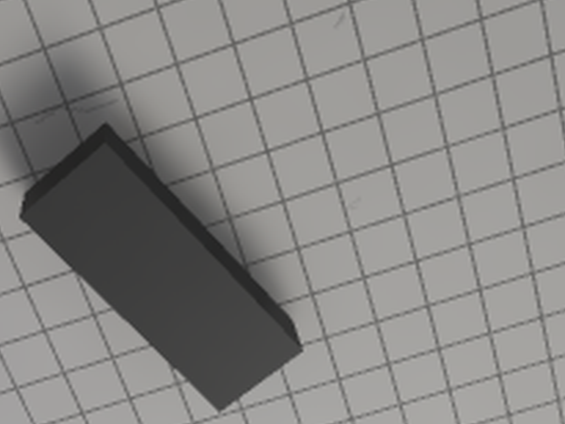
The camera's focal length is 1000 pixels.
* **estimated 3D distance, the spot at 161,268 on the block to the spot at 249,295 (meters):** 0.02
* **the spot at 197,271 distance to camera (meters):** 0.23
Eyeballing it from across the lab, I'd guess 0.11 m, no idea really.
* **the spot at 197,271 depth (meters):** 0.23
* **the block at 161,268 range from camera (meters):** 0.23
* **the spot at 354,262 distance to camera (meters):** 0.26
